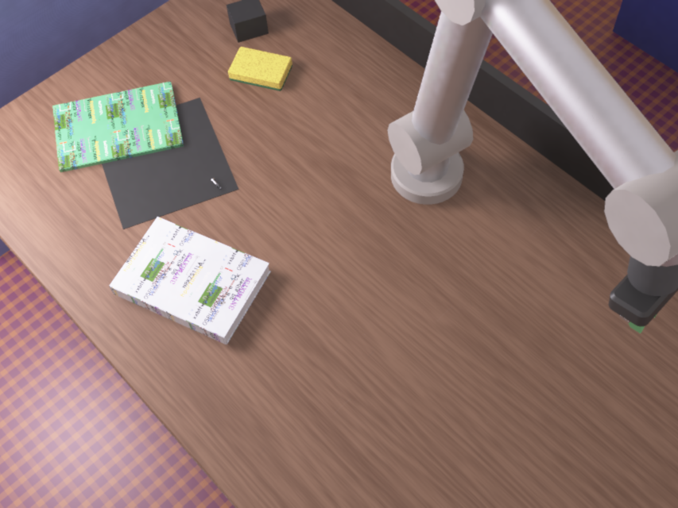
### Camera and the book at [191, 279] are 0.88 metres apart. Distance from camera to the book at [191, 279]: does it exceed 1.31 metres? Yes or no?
no

